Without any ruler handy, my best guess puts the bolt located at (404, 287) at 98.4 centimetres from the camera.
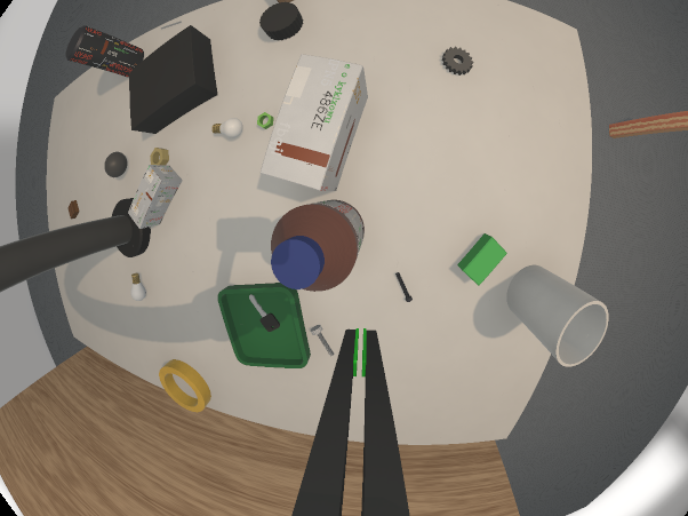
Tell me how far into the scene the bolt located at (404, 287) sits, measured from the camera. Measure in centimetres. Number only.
27.8
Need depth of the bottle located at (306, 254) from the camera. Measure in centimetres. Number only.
14.8
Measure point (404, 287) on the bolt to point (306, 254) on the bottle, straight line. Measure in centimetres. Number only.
16
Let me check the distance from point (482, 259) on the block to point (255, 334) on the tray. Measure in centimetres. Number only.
28.8
